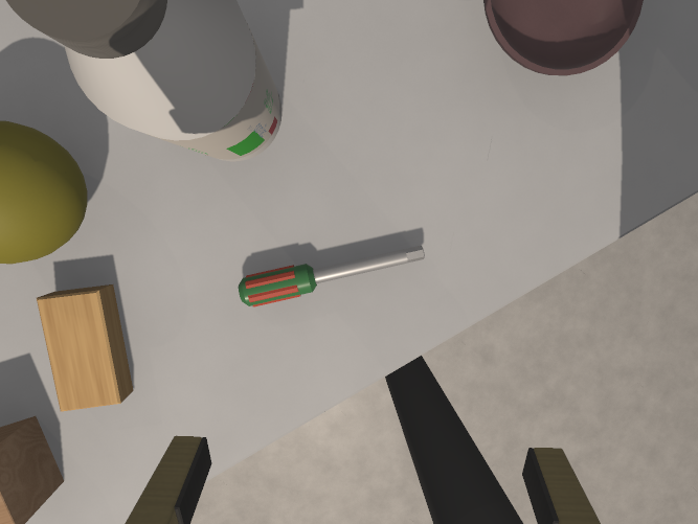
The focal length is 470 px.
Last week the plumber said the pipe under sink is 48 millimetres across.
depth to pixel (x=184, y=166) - 262 millimetres
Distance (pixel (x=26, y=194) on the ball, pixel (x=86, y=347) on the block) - 89 millimetres
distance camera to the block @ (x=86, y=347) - 253 millimetres
